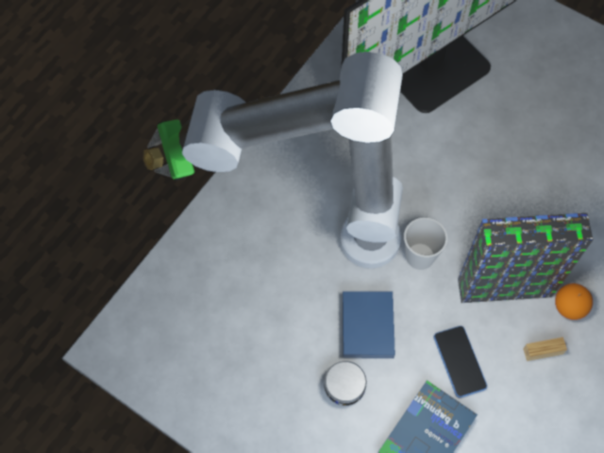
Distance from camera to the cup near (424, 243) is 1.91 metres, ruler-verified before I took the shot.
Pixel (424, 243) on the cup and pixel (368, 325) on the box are 0.23 metres apart.
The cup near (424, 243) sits 1.91 metres from the camera.
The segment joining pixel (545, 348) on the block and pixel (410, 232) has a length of 0.36 metres.
